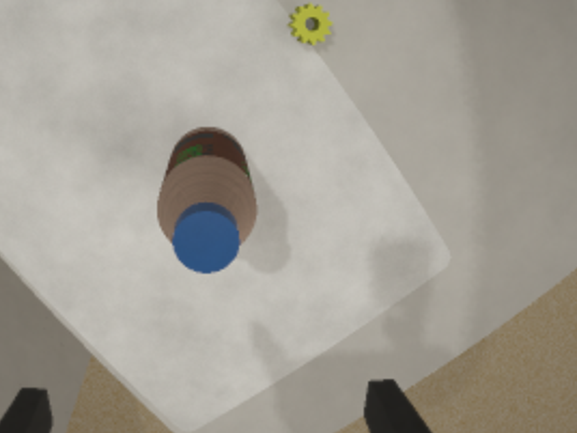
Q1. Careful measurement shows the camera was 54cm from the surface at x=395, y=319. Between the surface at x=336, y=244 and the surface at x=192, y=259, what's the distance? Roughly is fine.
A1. 22cm.

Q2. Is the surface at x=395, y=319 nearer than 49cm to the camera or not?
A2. No.

